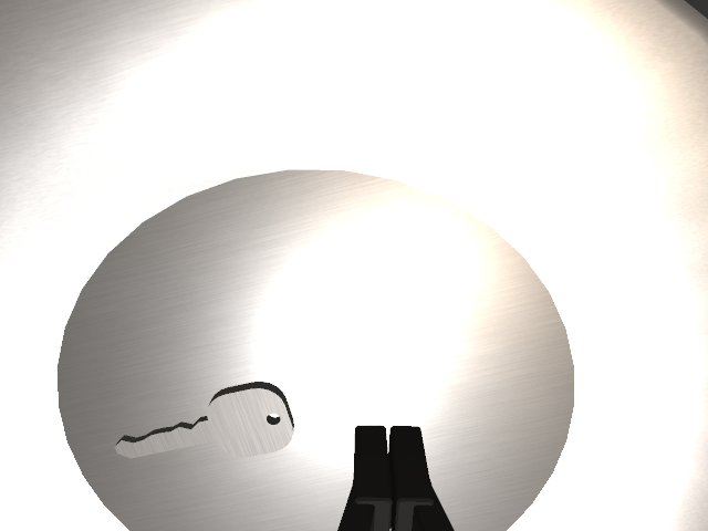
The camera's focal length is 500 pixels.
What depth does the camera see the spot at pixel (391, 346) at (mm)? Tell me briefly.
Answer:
About 139 millimeters.
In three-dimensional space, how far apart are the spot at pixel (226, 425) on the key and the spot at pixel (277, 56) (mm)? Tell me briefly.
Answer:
Roughly 100 millimeters.
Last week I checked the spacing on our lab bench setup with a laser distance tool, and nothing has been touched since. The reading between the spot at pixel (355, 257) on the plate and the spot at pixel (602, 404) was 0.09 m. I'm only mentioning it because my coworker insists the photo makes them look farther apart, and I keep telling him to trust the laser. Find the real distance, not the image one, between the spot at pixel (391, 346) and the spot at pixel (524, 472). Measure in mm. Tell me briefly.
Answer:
Straight line: 67 millimeters.
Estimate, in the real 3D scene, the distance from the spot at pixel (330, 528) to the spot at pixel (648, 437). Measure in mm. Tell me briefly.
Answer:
108 millimeters
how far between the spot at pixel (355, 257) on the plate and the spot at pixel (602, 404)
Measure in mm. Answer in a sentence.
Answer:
It's 90 millimeters.
